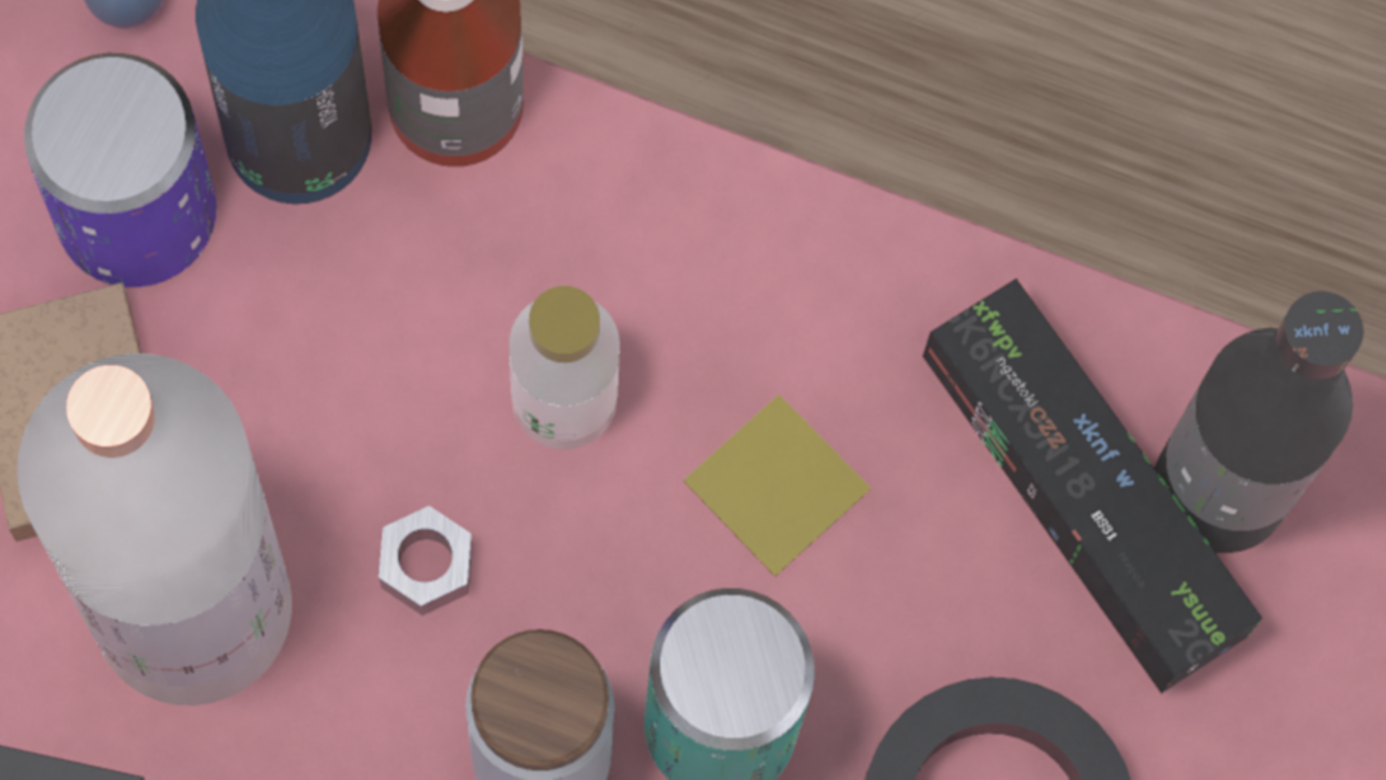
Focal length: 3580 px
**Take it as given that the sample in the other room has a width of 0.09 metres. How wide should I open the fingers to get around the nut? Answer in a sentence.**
My estimate is 0.04 metres.

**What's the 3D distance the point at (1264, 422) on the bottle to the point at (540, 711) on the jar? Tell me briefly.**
About 0.31 metres apart.

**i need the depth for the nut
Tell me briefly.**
Depth: 1.57 metres.

